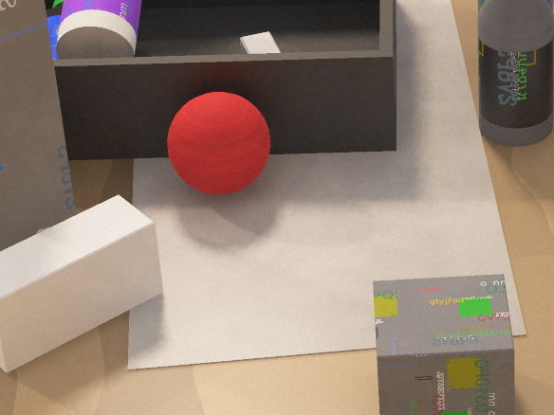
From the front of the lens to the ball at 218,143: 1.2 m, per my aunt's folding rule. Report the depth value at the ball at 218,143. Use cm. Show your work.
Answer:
Distance from the camera ≈ 120.0 cm (given)
No estimate is needed, so the answer is 120.0 cm.
